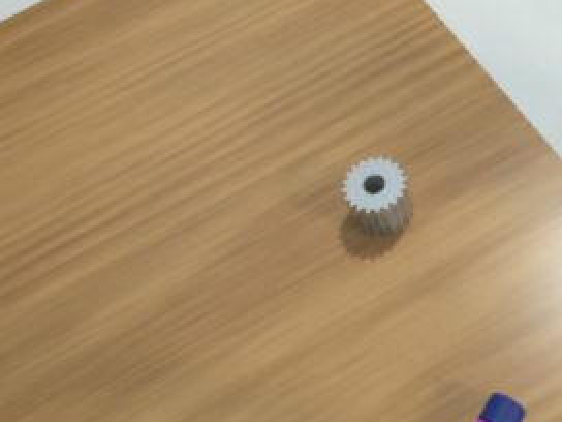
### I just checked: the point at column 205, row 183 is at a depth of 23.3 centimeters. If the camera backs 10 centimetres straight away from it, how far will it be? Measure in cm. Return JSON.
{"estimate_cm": 33.3}

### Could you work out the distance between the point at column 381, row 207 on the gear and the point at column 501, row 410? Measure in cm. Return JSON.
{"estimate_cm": 6.8}

